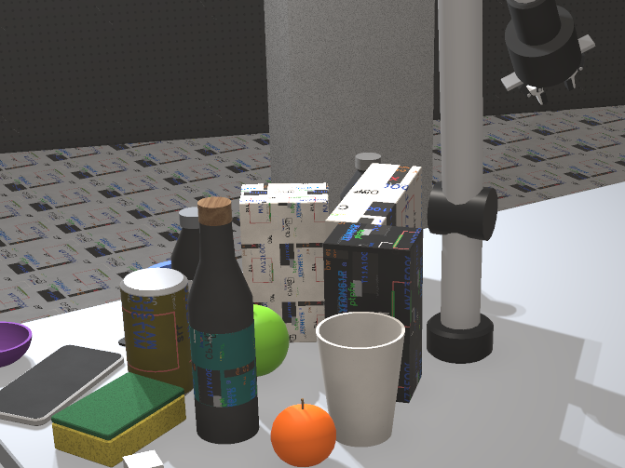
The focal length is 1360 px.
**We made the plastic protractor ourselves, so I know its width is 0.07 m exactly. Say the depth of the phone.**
1.38 m.

